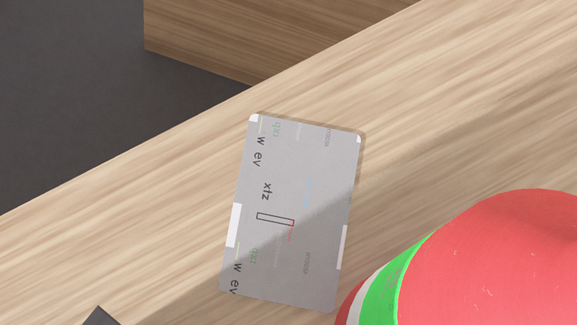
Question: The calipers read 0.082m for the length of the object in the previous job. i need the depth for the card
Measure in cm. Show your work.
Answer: Physical size ≈ 8.5 cm
Edges: (275, 302), (308, 124)
Apparent size = √((308 − 275)² + (302 − 124)²) = 181 px
Focal length ≈ 1190 px
Depth = focal length × physical size / apparent size = 1190 × 8.5 / 181 = 55.9 cm
